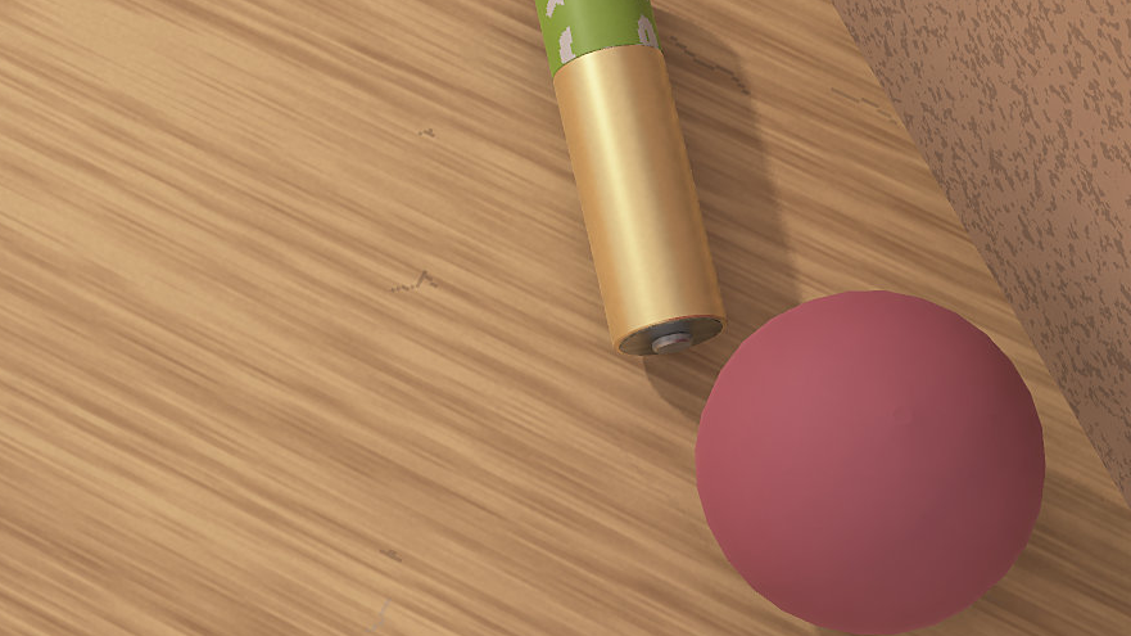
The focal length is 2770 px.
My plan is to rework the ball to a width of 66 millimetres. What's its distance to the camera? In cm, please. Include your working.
Physical size ≈ 3.9 cm
Endpoints: (696, 462), (1044, 462)
Apparent size = 1044 - 696 = 348 px
Distance from the camera = focal length × physical size / apparent size = 2770 × 3.9 / 348 = 31.0 cm
